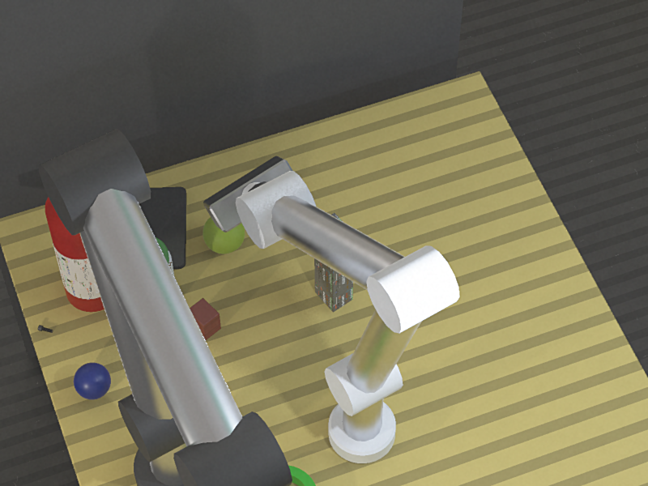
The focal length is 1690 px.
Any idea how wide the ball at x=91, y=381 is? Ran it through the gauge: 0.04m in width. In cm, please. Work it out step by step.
Physical span = 4.0 cm (from the question)
Answer: 4.0 cm
